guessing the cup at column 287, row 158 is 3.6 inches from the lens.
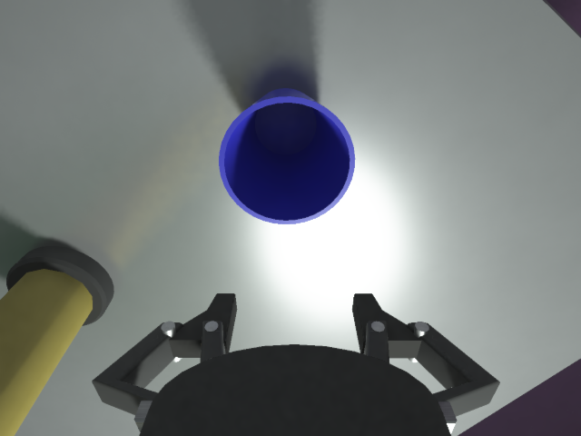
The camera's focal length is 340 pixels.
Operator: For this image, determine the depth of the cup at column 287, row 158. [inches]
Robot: 10.6 inches.
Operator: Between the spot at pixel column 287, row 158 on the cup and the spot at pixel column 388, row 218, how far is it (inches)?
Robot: 4.4 inches.
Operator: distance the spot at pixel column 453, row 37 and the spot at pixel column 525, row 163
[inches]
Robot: 4.9 inches.
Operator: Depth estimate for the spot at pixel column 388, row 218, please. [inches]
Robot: 12.2 inches.
